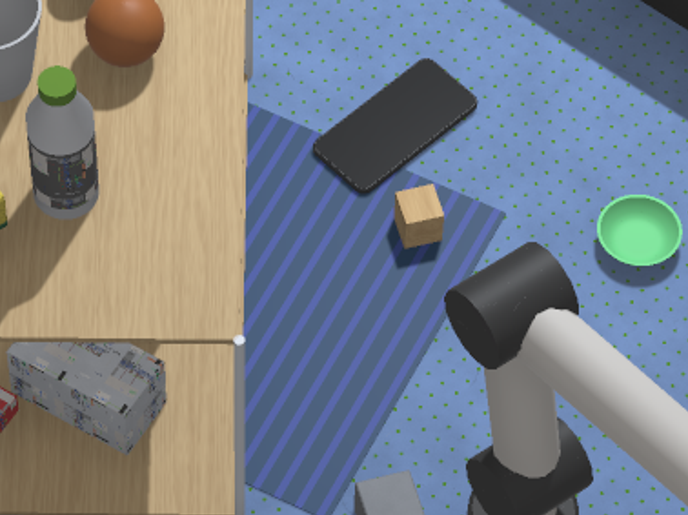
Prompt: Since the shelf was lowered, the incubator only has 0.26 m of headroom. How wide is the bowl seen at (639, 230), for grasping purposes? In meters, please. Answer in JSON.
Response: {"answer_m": 0.08}

